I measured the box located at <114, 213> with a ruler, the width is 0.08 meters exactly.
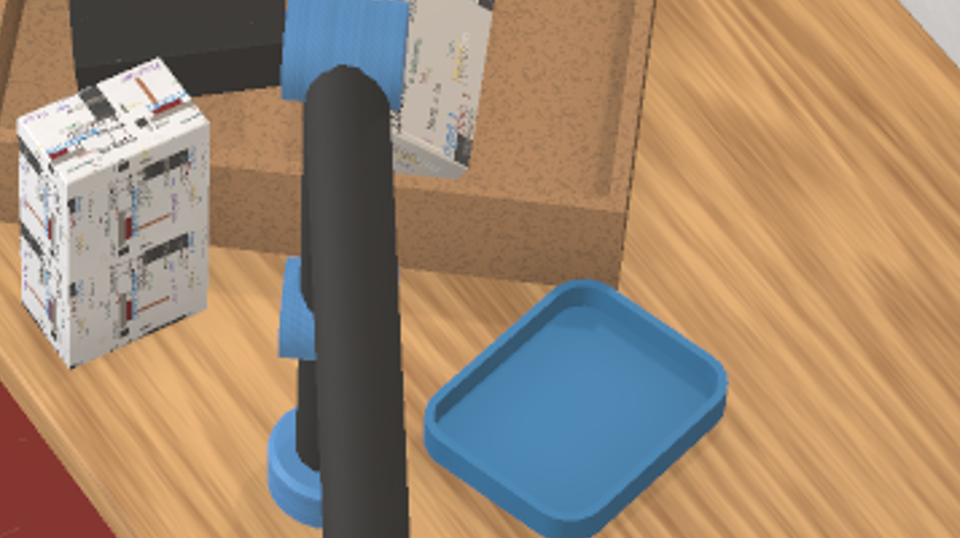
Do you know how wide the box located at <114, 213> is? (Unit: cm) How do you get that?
Real size = 8.0 cm (from the question)
Answer: 8.0 cm
